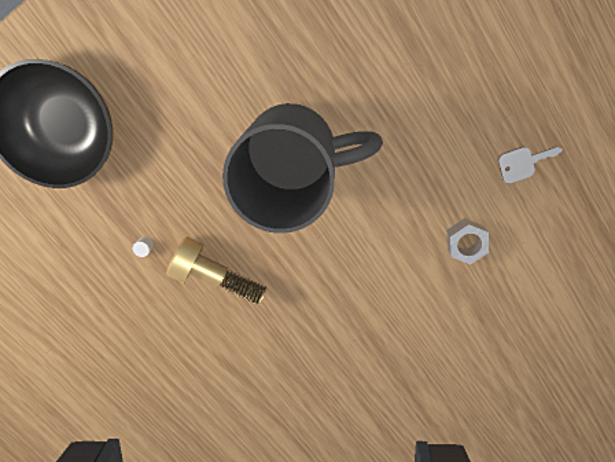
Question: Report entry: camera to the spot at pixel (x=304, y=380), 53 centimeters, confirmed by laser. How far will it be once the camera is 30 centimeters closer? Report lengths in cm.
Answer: That comes to 23 centimeters.

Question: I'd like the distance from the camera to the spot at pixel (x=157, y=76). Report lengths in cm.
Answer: 43.4 centimeters.

